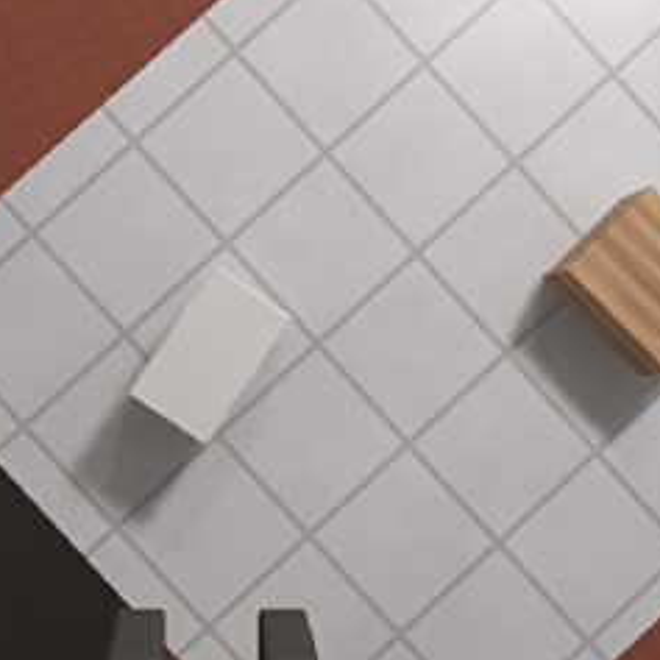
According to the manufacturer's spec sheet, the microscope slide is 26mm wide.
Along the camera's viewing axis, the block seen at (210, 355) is 384mm out.
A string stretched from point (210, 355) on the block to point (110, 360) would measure 52mm.
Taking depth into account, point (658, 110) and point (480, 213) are 87mm apart.
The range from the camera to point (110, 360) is 411mm.
